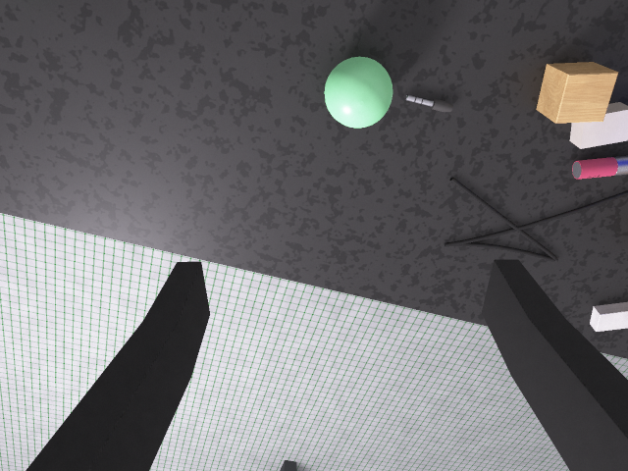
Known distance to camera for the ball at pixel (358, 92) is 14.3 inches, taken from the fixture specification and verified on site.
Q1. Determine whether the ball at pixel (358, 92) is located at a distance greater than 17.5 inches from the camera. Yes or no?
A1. no

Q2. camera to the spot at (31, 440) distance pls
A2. 71.7 inches

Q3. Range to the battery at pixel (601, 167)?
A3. 17.5 inches

